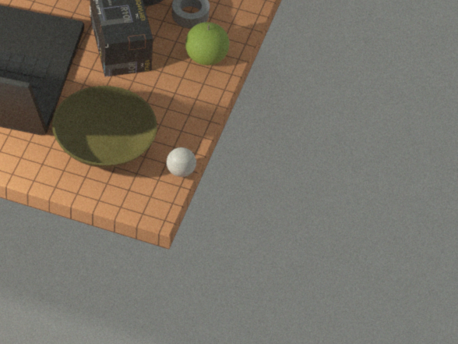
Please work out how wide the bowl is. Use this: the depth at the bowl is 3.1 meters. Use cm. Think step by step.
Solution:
Distance from the camera = 310.0 cm, as given
Endpoints: (52, 126), (156, 126)
Apparent span = 156 - 52 = 104 px
Focal length ~ 2240 px
True span = distance from the camera * apparent span / focal length = 310.0 * 104 / 2240 = 14.4 cm
